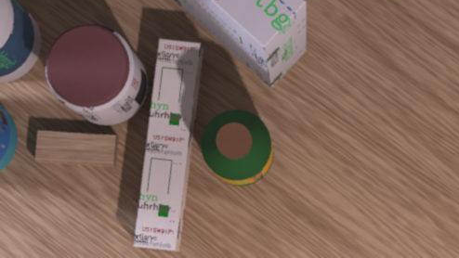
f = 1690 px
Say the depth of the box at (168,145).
1.52 metres

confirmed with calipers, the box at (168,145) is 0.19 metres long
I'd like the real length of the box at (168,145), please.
0.19 metres

